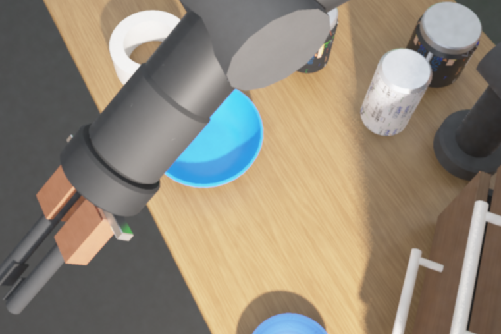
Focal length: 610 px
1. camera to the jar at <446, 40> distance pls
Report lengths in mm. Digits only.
791
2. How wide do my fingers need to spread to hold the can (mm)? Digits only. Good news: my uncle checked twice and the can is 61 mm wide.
61
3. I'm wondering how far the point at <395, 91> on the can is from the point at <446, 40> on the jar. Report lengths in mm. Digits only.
119
